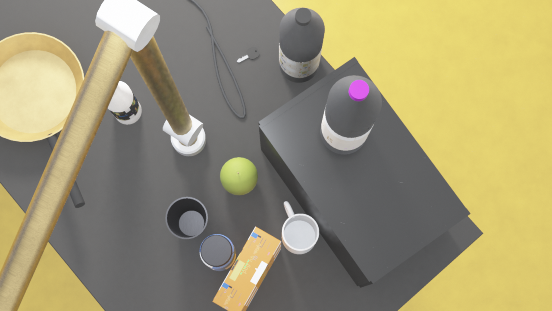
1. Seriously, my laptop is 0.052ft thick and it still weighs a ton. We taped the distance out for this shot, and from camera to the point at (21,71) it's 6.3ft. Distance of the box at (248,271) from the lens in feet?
5.4ft
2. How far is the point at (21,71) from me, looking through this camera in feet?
6.3ft
